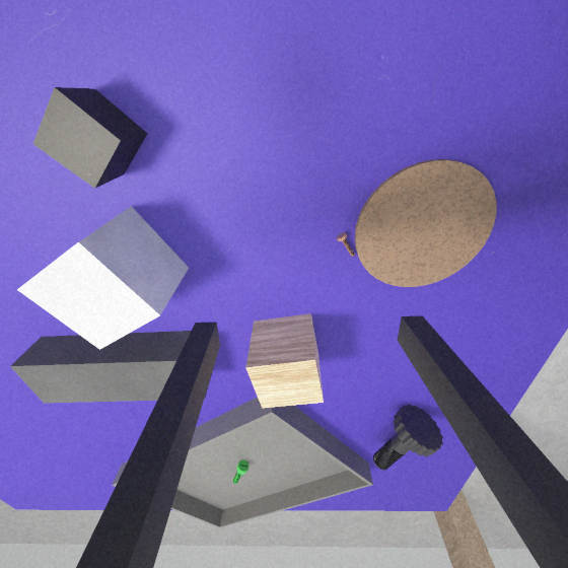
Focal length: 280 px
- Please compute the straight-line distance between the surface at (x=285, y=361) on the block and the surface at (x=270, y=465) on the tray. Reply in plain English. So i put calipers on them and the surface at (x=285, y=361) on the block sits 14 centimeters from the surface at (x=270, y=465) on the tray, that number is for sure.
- Taking depth into account, the surface at (x=285, y=361) on the block and the surface at (x=270, y=465) on the tray are 14 centimeters apart.
